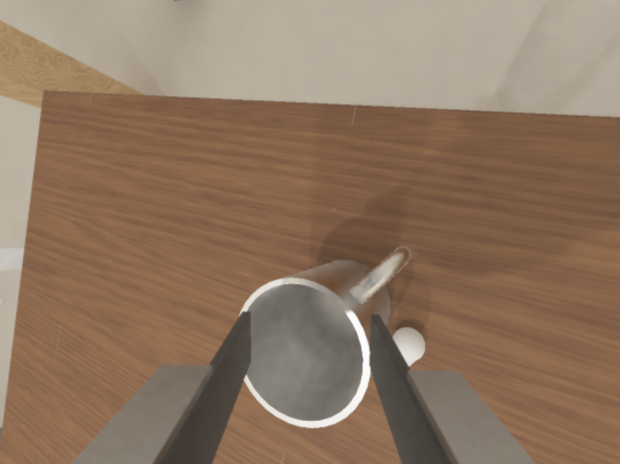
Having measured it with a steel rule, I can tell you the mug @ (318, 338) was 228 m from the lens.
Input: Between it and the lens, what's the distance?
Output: That 228 m doesn't fit this picture. I'd estimate 228 mm.
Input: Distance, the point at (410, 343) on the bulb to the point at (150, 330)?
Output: 300 mm
